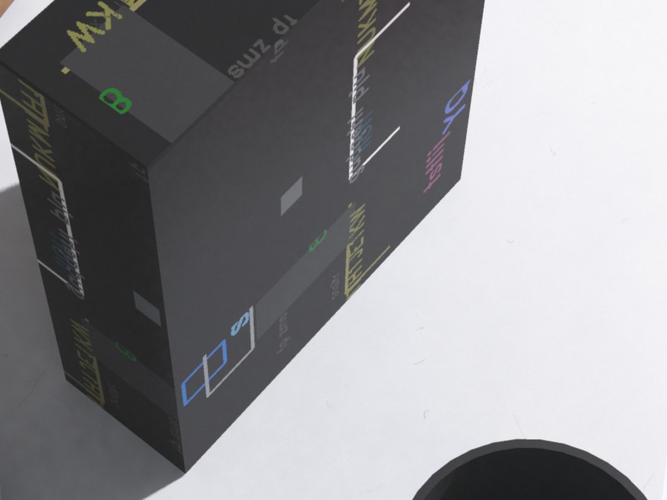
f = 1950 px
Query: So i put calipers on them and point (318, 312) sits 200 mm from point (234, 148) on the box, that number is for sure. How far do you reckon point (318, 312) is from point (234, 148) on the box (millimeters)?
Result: 200 mm
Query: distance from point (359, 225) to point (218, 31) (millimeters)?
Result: 201 mm
